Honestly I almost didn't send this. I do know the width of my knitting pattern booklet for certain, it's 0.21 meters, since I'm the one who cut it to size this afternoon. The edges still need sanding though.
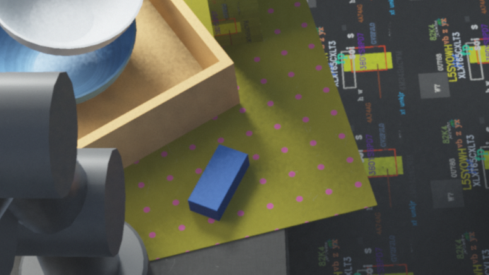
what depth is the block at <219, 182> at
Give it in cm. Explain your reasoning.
Actual span: about 3.9 cm
Edges: (202, 173), (235, 191)
Span in pixels = sqrt((235 - 202)^2 + (191 - 173)^2) = 38 px
Focal length: about 1440 px
Distance = focal length * actual span / span in pixels = 1440 * 3.9 / 38 = 147.8 cm
